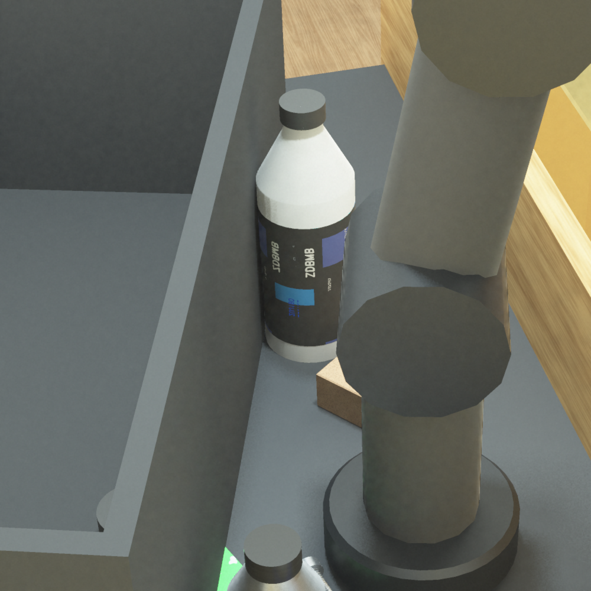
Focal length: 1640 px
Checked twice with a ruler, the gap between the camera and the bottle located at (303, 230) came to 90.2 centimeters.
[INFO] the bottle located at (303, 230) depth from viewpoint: 90.2 centimeters
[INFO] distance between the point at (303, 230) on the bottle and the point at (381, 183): 21.2 centimeters
